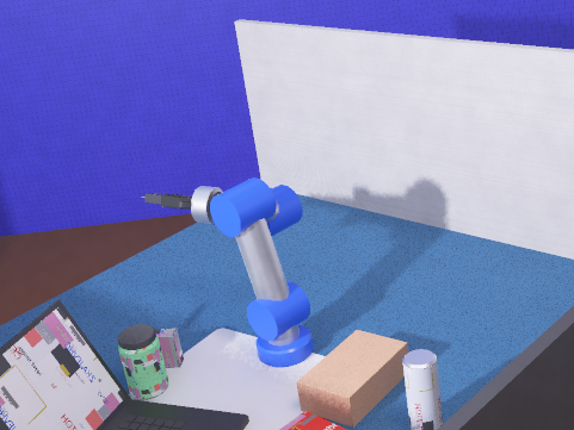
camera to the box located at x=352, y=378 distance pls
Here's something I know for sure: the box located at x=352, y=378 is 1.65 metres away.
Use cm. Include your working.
Distance ≈ 165.0 cm (given)
So the depth is 165.0 cm.
